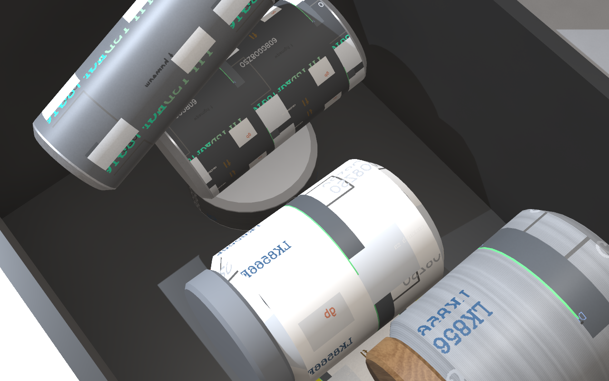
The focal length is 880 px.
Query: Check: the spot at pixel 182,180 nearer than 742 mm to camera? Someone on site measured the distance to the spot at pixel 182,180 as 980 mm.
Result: no
